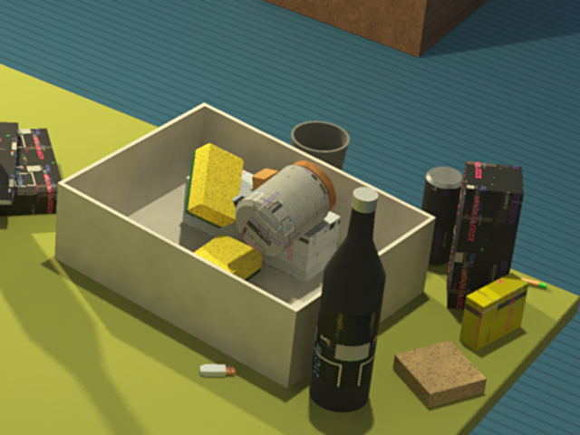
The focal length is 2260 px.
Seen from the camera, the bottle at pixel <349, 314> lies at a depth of 2.74 m.
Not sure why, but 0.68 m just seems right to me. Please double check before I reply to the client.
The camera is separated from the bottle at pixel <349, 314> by 2.74 m.
